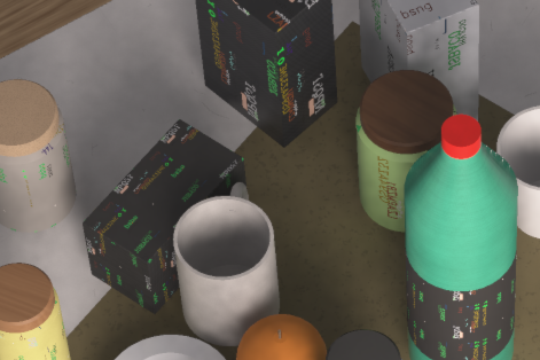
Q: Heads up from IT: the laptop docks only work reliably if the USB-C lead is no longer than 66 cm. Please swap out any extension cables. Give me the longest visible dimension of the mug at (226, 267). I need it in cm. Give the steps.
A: Distance: about 267.8 cm
Edge pixels: (218, 196), (237, 345)
Size in pixels = sqrt((237 - 218)^2 + (345 - 196)^2) = 150 px
Focal length: about 3250 px
Physical size = distance * size in pixels / focal length = 267.8 * 150 / 3250 = 12.4 cm
